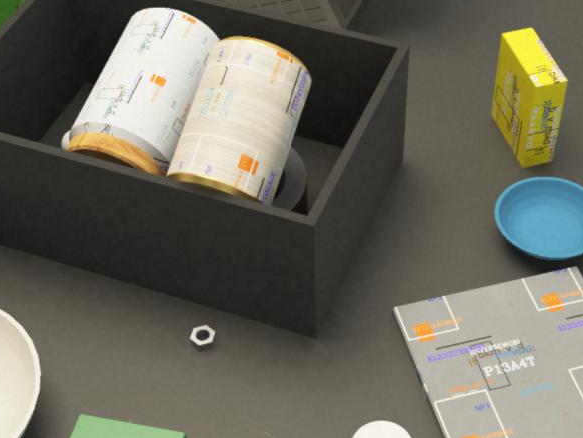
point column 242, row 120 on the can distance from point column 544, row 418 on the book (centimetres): 29
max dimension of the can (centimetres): 11
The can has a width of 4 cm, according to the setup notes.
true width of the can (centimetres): 4
